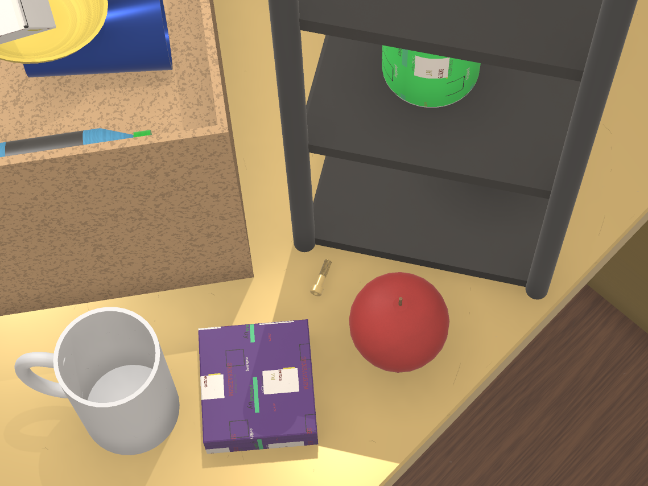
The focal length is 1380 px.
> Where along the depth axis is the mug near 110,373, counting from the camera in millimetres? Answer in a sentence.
The mug near 110,373 sits about 1008 mm away.
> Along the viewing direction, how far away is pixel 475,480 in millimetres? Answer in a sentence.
I'd say 1879 mm.
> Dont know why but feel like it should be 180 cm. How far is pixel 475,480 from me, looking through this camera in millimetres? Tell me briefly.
Looks like 1879 mm.
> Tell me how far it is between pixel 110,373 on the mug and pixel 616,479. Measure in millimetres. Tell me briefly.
~1053 mm
